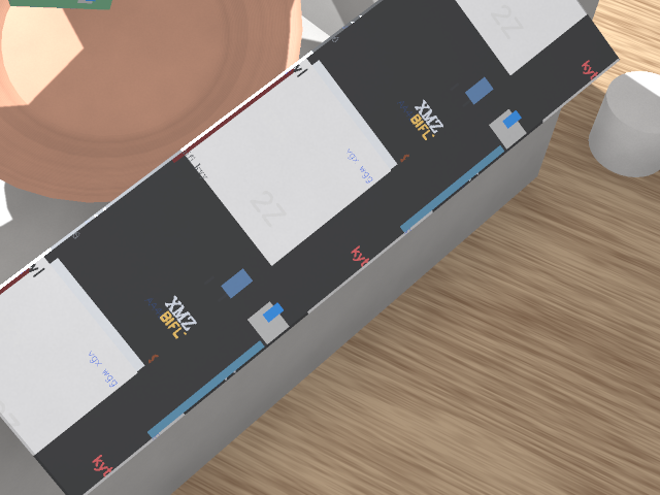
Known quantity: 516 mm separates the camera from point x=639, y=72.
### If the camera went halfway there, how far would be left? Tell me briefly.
It works out to 258 mm.

